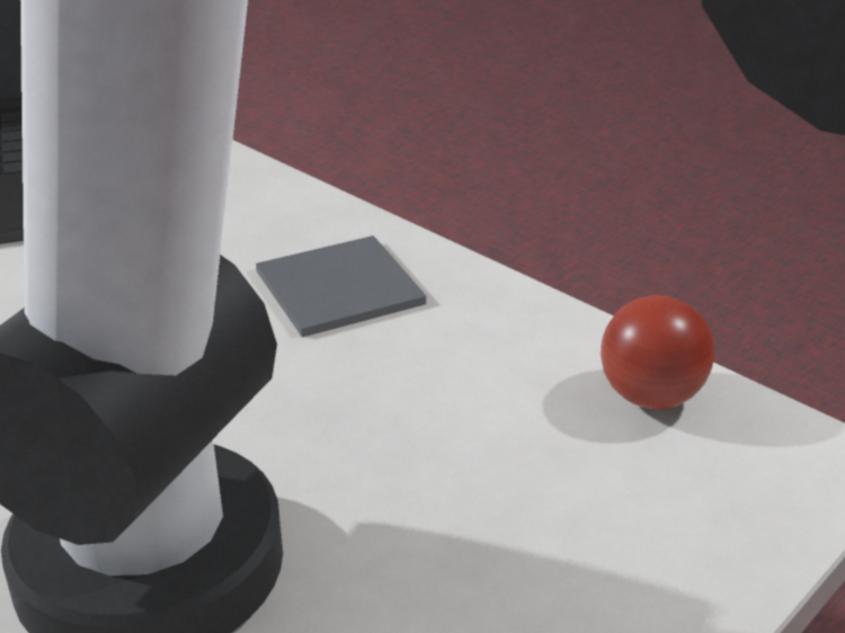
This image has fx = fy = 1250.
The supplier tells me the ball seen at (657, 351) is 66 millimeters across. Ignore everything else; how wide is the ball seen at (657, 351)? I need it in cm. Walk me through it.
True size = 6.6 cm (as stated)
So the width is 6.6 cm.
